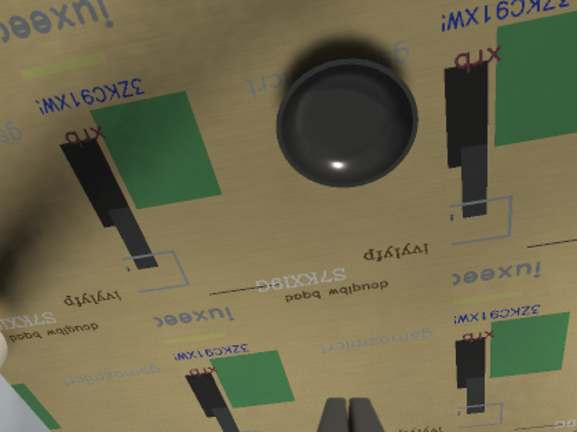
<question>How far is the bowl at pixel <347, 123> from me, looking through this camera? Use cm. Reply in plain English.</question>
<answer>The depth of the bowl at pixel <347, 123> is 32.3 centimeters.</answer>
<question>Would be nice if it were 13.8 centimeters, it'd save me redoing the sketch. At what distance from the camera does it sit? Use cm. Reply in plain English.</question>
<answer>The bowl at pixel <347, 123> is at a depth of 32.3 centimeters.</answer>
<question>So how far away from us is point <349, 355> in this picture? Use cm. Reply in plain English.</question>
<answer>The z-distance from the camera to point <349, 355> is 45.7 centimeters.</answer>
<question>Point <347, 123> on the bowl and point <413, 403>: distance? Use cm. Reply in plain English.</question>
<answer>The distance from point <347, 123> on the bowl to point <413, 403> is 30.1 centimeters.</answer>
